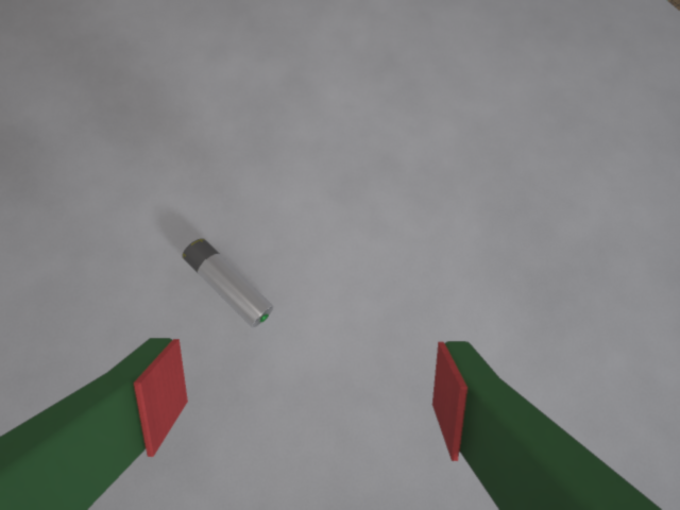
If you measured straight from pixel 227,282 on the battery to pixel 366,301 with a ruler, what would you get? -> approximately 7 cm
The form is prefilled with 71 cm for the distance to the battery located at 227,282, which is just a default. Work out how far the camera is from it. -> approximately 17 cm
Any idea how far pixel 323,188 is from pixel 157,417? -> approximately 14 cm
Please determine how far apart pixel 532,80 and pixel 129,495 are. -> approximately 31 cm
